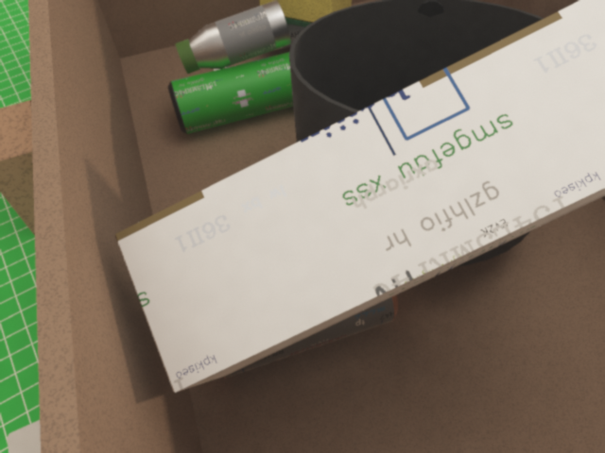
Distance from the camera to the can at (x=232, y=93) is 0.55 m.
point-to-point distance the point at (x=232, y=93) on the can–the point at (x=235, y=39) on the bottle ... 0.055 m
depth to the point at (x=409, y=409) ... 0.39 m
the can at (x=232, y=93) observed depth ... 0.55 m
